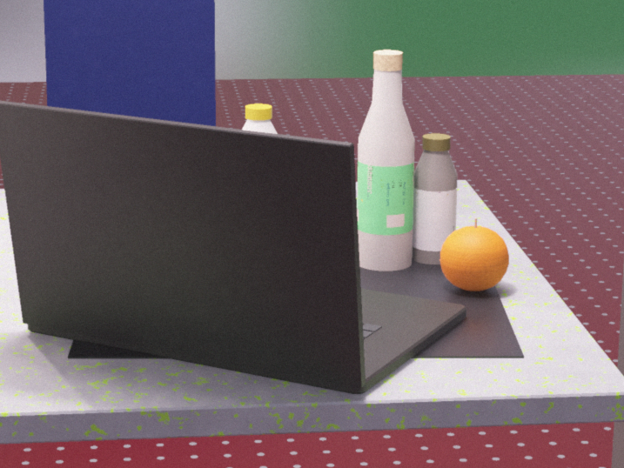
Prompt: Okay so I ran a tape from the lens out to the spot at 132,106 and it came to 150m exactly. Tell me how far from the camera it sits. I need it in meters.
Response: About 3.97m, going by the photo. Is 150m a typo?

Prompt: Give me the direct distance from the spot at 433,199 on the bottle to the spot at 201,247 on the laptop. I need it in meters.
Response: 0.41m

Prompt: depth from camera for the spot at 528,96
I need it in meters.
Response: 6.04m

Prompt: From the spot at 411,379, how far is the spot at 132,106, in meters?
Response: 2.56m

